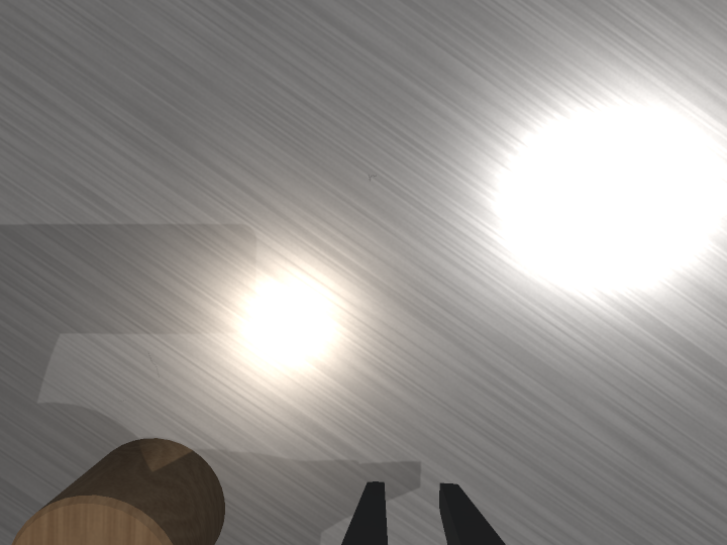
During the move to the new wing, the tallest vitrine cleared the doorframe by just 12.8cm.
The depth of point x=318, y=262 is 12cm.
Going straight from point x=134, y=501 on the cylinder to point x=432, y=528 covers 7.5cm.
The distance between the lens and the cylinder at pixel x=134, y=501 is 9.7cm.
